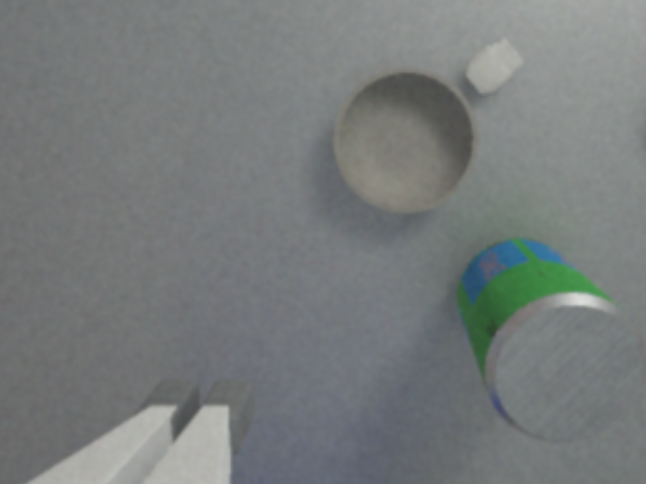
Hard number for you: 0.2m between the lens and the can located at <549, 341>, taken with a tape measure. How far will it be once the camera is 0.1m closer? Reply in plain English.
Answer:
That comes to 0.1m.
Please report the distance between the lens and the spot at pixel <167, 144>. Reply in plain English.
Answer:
The spot at pixel <167, 144> sits 0.287m from the camera.
